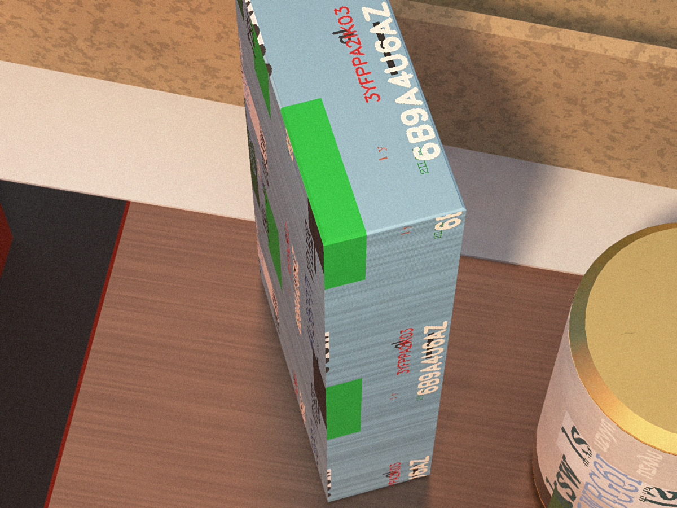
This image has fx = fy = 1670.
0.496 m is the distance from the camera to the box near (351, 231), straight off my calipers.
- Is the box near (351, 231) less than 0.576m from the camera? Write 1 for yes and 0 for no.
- 1
